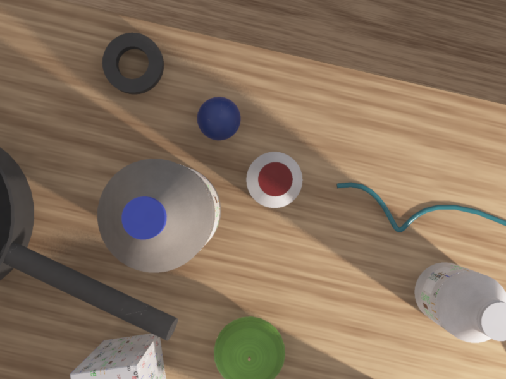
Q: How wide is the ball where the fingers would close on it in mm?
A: 42
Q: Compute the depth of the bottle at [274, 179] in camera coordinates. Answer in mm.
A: 879
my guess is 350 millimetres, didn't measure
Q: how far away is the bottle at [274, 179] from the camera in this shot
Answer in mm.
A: 879
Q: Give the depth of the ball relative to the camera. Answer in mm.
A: 972
